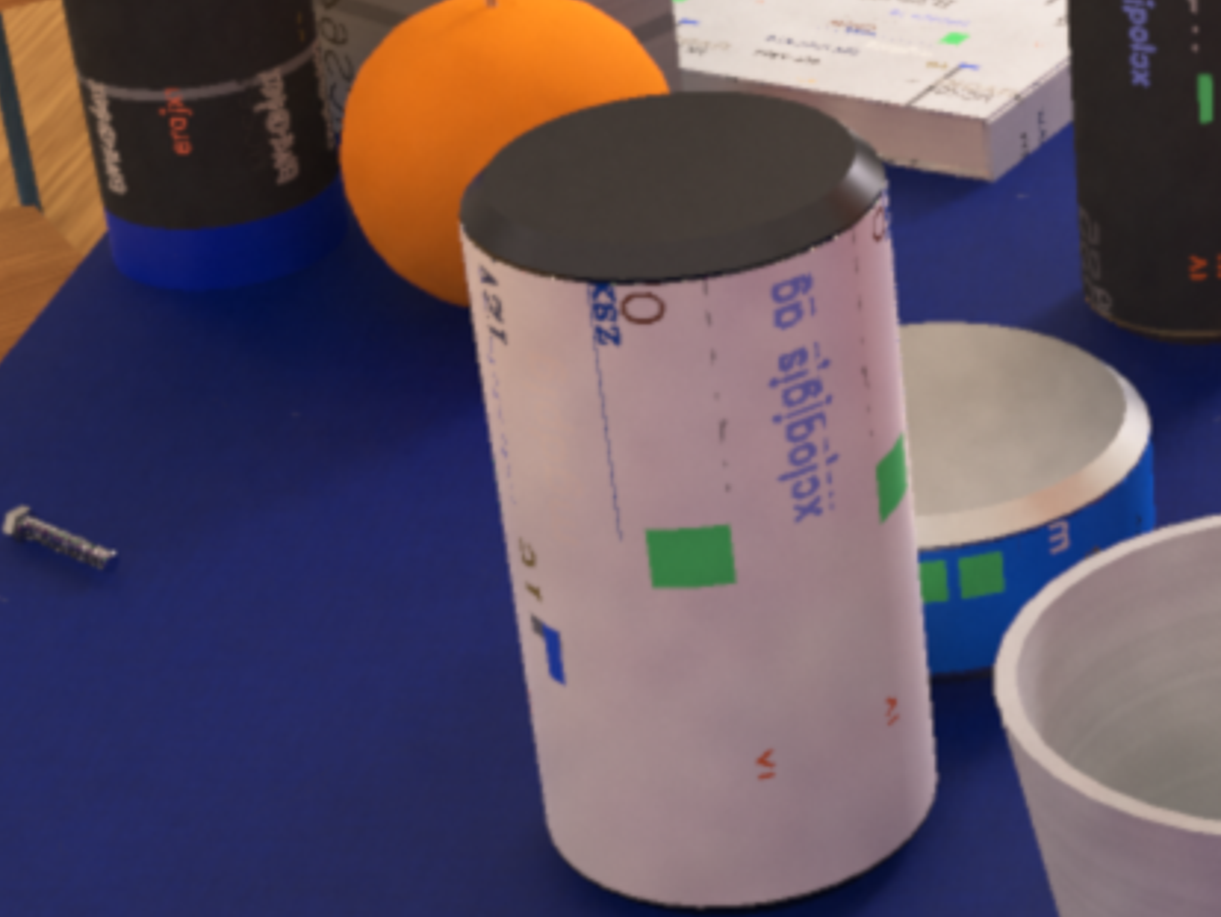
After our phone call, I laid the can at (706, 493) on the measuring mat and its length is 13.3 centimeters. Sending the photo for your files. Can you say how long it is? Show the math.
Physical size = 13.3 cm (as stated)
No estimate is needed, so the answer is 13.3 cm.
